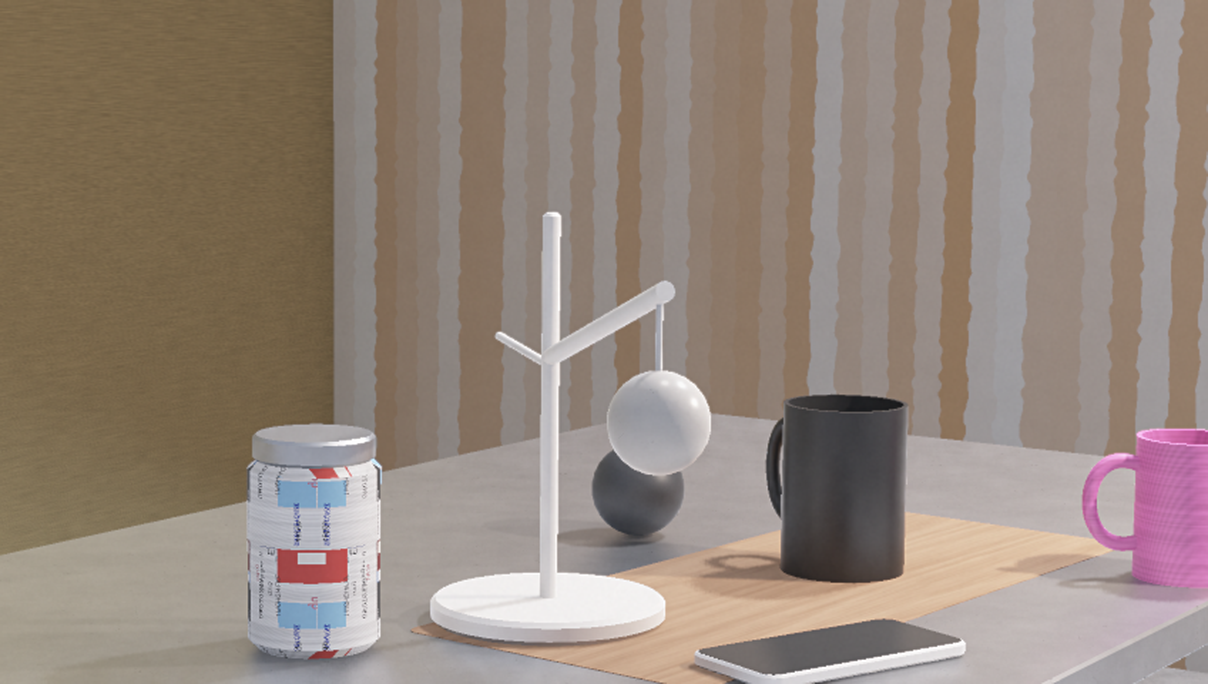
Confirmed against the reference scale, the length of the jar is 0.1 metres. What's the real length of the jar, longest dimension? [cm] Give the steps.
Physical size ≈ 10.0 cm (your figure)
Answer: 10.0 cm
